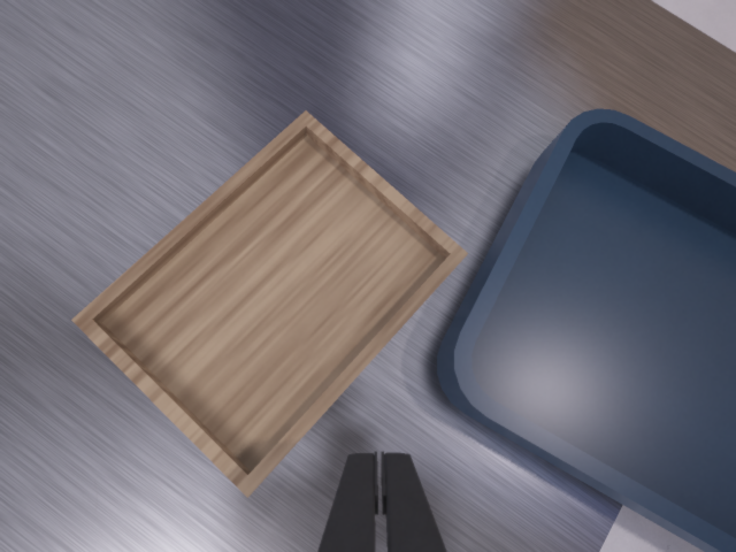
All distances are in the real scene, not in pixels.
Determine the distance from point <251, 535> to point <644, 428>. Around 16.7 cm.
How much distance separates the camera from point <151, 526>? Around 18.6 cm.
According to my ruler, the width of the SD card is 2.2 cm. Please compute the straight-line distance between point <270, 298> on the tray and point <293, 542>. Around 9.6 cm.
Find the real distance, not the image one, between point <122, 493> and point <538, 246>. Around 20.1 cm.
